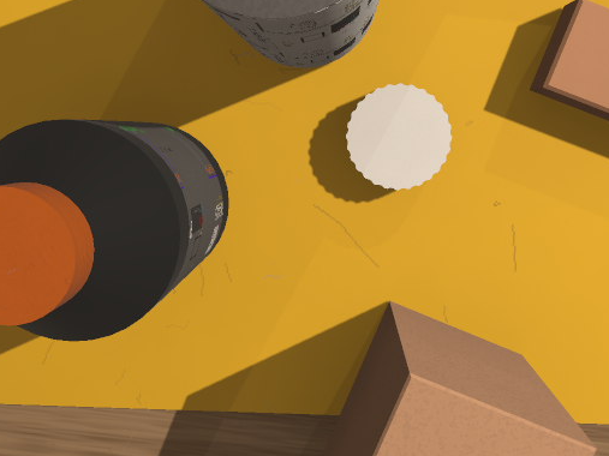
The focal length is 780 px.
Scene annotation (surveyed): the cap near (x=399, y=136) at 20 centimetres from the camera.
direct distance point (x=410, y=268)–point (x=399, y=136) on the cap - 4 centimetres
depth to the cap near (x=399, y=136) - 20 centimetres
